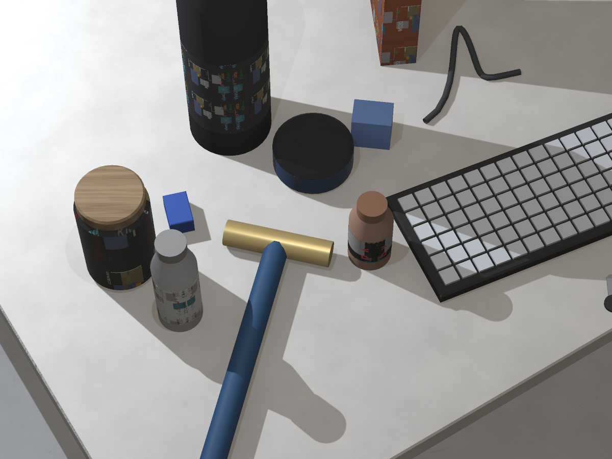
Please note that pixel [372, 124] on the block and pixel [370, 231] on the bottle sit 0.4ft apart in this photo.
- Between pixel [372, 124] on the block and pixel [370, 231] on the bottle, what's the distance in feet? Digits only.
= 0.4
